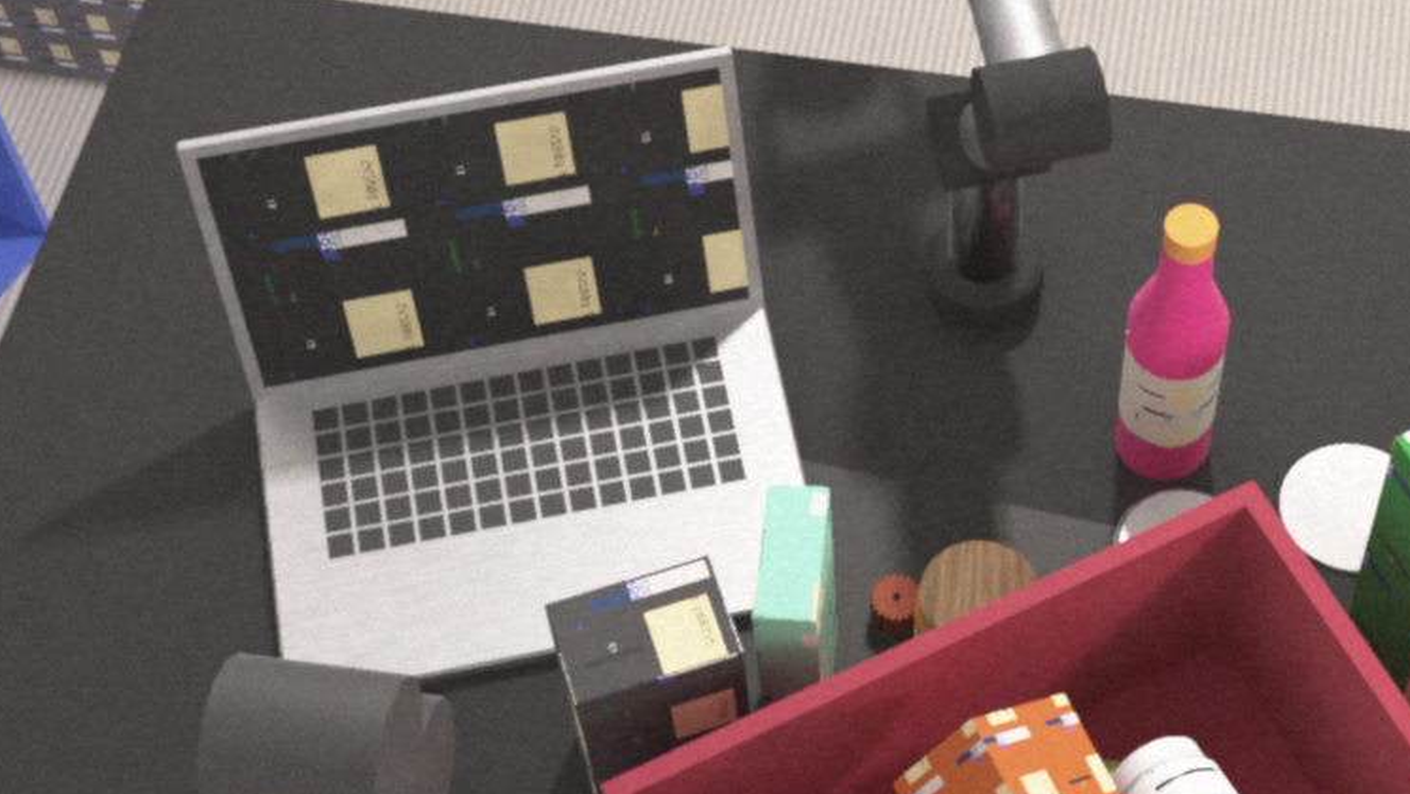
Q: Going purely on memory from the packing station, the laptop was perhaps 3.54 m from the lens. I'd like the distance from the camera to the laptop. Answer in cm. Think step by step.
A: True span ≈ 33.4 cm
Opposite edges: (257, 420), (769, 331)
Span in the image = √((769 − 257)² + (420 − 331)²) = 520 px
Focal length ≈ 2690 px
Distance = focal length × true span / span in the image = 2690 × 33.4 / 520 = 172.8 cm
